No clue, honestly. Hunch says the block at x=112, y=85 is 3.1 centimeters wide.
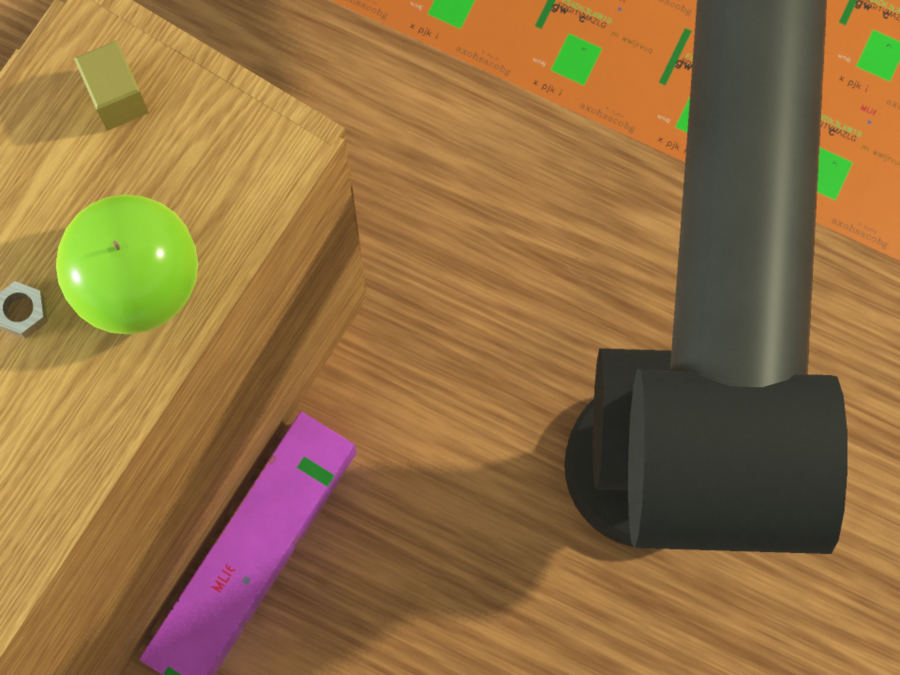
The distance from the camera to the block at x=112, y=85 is 114.9 centimeters.
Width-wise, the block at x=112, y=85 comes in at 2.5 centimeters.
